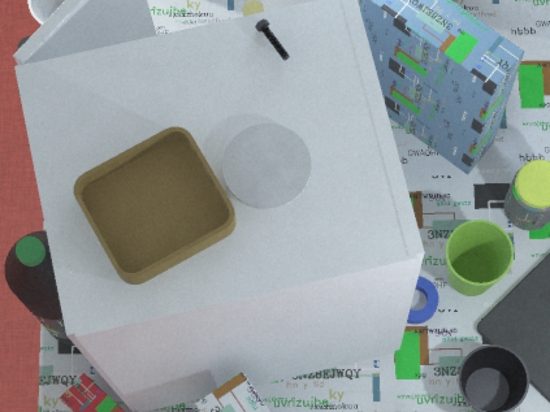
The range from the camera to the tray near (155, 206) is 1.38 meters.
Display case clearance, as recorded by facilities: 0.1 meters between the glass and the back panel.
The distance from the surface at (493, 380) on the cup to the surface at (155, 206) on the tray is 0.62 meters.
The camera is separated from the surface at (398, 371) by 1.81 meters.
